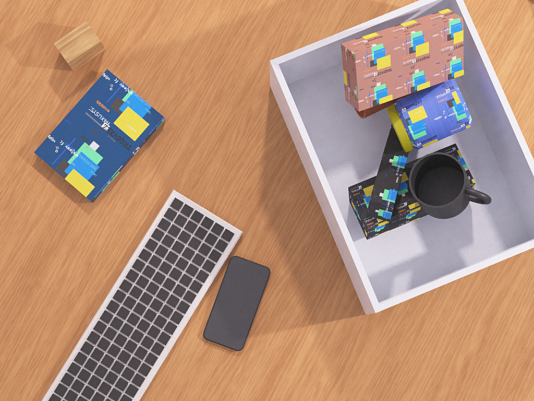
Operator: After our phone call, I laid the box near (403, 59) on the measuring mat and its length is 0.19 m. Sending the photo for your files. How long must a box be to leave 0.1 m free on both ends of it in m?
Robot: It works out to 0.39 m.
